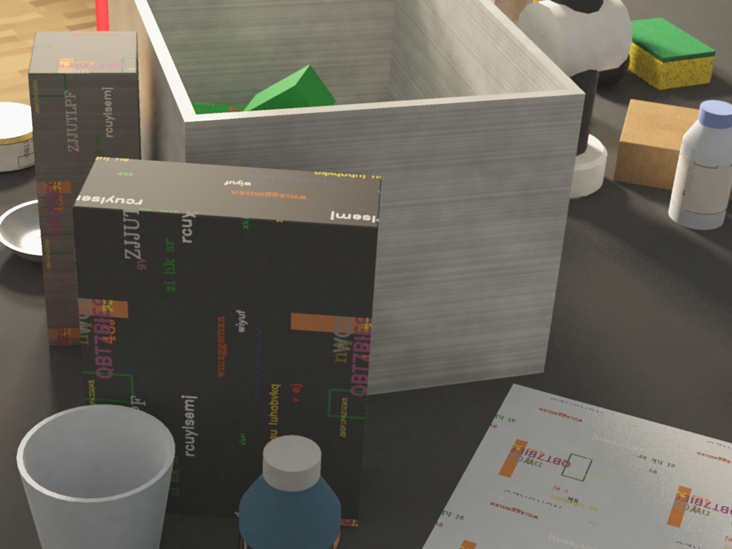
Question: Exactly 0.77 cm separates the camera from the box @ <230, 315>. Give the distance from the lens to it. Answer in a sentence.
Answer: Roughly 0.766 metres. The 0.77 cm figure must have the wrong number or unit.

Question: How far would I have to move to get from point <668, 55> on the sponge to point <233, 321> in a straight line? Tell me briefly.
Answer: Estimated: 0.824 metres.

